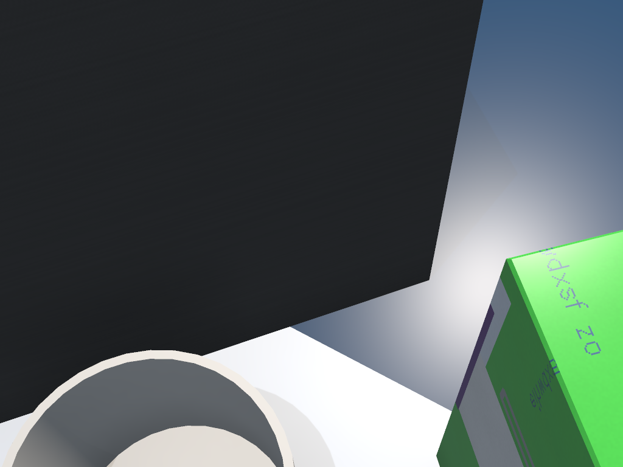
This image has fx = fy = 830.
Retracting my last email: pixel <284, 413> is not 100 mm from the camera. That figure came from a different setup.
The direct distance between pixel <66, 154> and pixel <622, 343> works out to 141 mm.
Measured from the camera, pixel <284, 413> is 332 mm away.
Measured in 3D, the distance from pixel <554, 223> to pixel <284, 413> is 148 mm.
